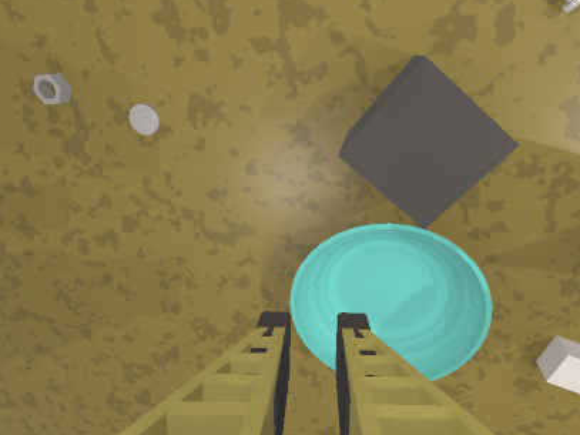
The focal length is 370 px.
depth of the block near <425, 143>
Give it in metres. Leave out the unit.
0.146
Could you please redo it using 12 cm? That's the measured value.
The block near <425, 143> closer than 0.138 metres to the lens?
Yes
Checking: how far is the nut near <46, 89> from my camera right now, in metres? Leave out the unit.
0.189
